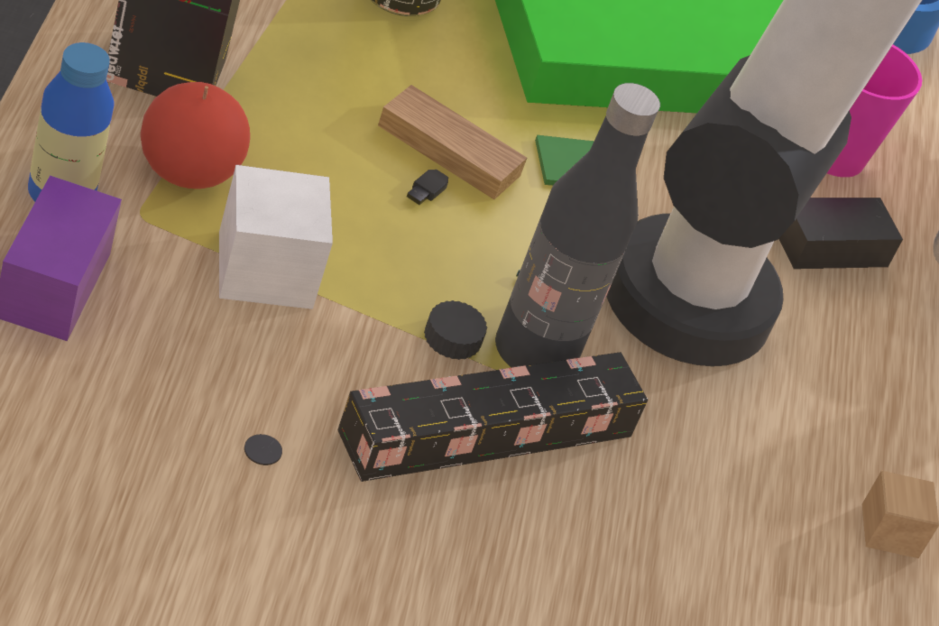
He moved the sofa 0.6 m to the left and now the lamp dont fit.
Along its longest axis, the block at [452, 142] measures 0.1 m.
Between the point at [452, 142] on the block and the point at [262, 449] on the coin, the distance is 0.3 m.
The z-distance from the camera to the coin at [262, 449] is 1.4 m.
